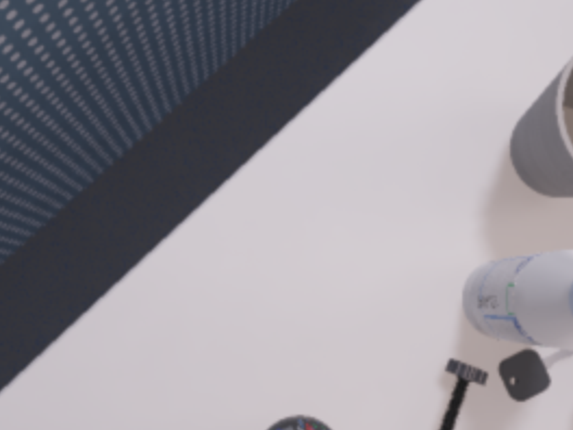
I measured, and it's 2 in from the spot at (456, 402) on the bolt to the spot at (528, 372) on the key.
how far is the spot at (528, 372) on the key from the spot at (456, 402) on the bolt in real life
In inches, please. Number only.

2

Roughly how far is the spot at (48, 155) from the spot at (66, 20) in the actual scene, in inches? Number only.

10.7

